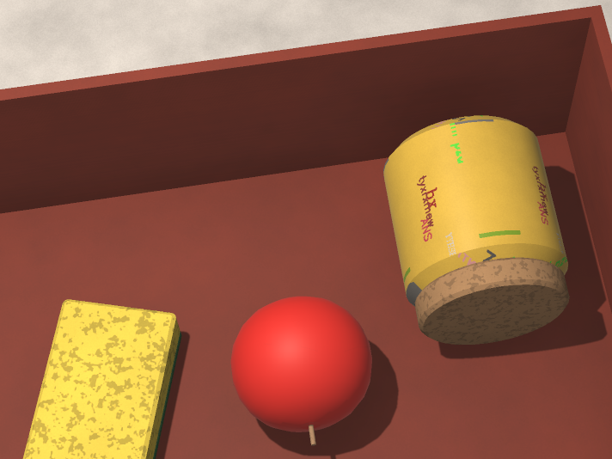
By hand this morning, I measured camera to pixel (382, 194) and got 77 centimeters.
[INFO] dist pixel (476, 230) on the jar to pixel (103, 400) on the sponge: 19 centimeters
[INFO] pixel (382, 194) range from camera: 77 centimeters
